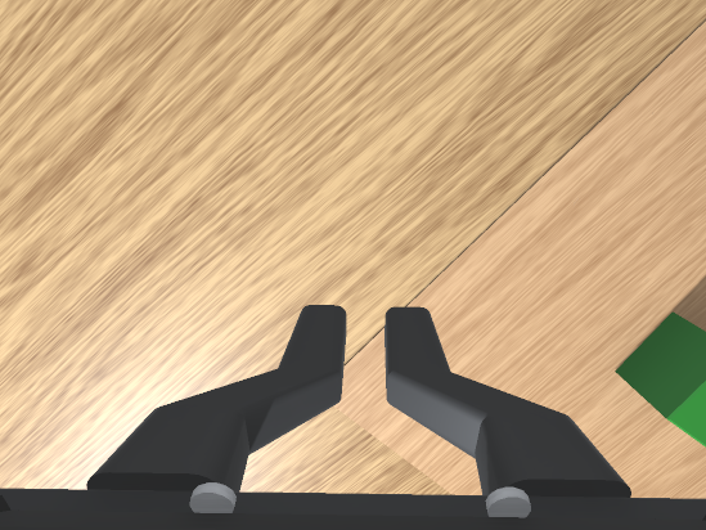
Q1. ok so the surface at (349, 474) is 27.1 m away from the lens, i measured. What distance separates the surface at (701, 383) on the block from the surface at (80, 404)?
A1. 30.1 cm

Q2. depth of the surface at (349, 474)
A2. 27.1 m can't be right. It looks like about 27.1 cm.

